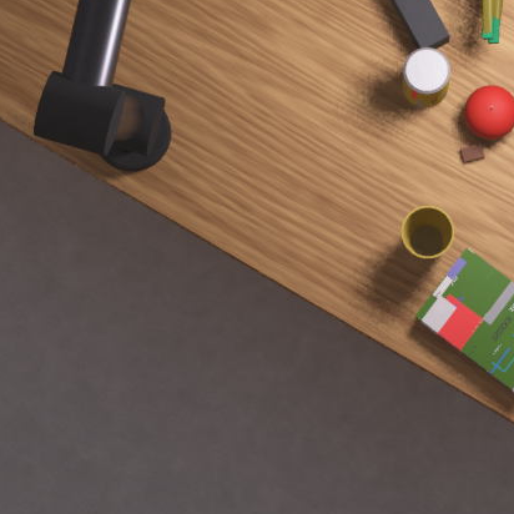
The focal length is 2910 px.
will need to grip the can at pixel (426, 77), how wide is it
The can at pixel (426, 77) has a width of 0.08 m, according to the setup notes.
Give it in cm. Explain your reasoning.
Actual span: about 8.0 cm (from the question)
So the width is 8.0 cm.
